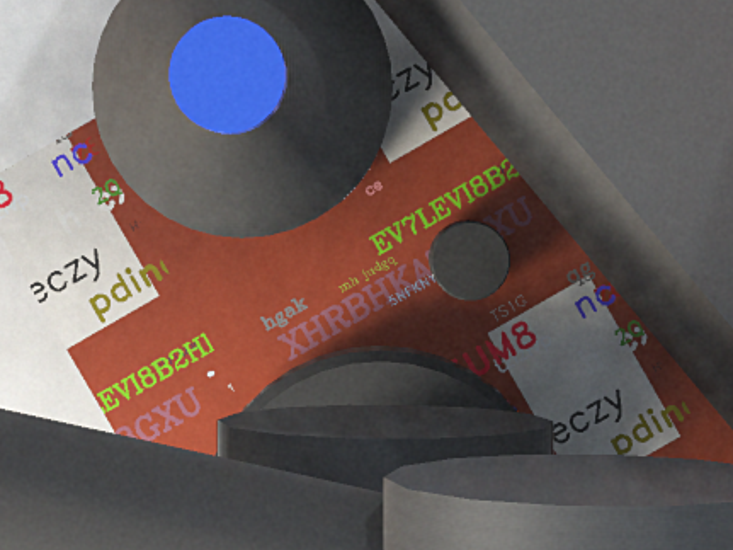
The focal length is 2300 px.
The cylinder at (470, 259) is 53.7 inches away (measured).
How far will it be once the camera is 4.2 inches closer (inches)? 49.5 inches
